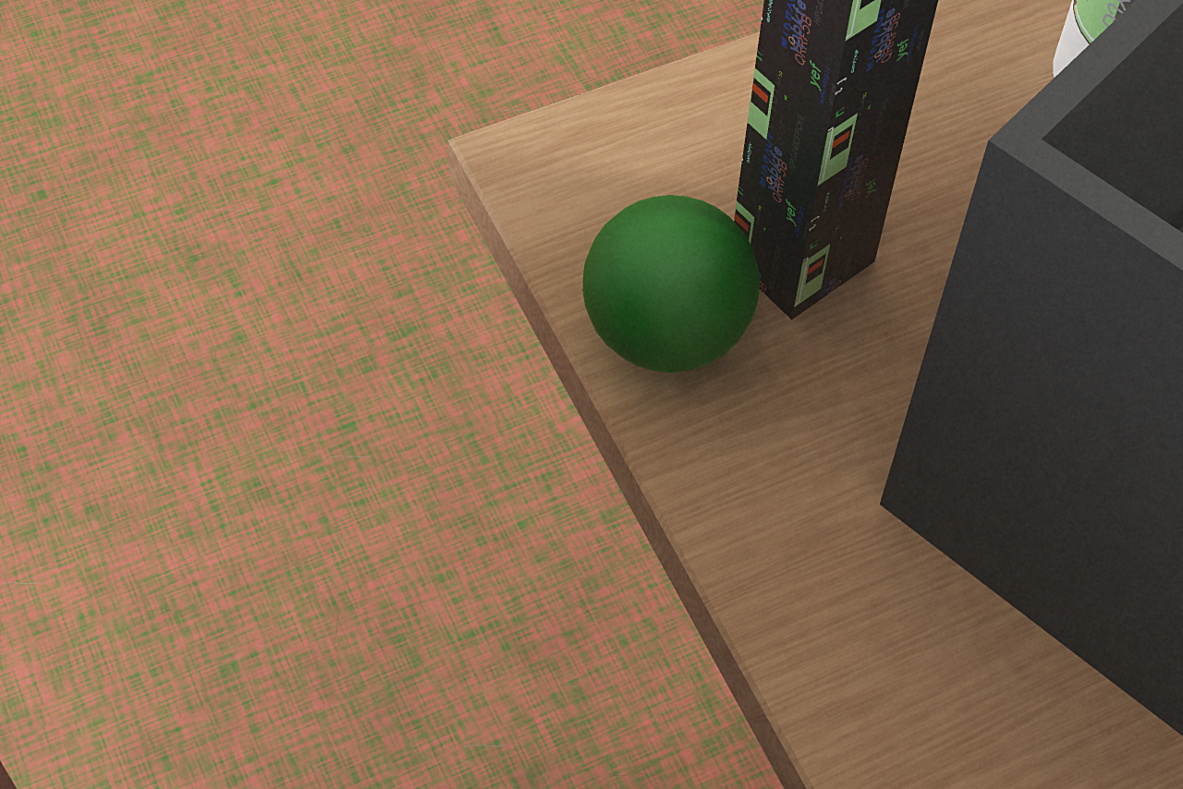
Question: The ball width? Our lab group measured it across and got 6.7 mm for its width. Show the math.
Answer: 6.7 mm can't be right, so I'll go by the picture.
Depth: about 77.4 cm
Opposite edges: (592, 323), (749, 244)
Size in the image = sqrt((749 - 592)^2 + (323 - 244)^2) = 176 px
Focal length: about 2020 px
Actual size = depth * size in the image / focal length = 77.4 * 176 / 2020 = 6.7 cm
